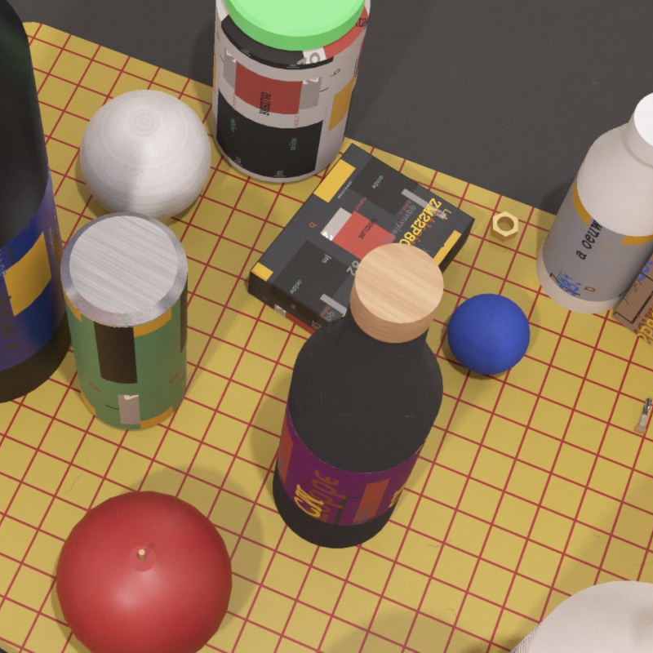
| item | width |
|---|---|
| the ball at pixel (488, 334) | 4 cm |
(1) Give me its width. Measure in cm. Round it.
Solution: 4 cm
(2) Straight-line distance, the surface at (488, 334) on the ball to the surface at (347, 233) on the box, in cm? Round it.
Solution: 9 cm
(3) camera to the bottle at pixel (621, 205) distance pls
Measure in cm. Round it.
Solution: 67 cm
